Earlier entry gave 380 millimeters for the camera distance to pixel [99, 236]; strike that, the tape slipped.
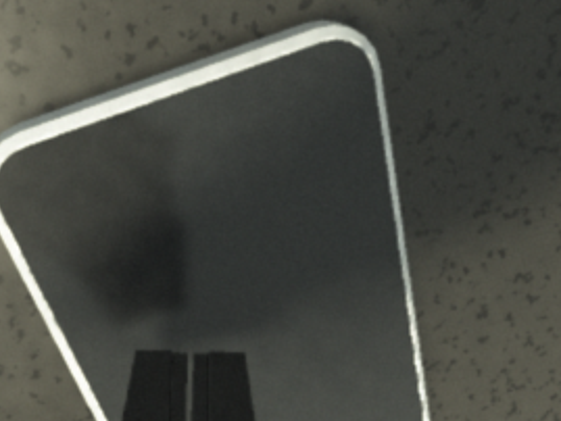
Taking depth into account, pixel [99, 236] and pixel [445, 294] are 88 millimeters apart.
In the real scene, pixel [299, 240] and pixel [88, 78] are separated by 51 millimeters, point to point.
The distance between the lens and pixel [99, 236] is 113 millimeters.
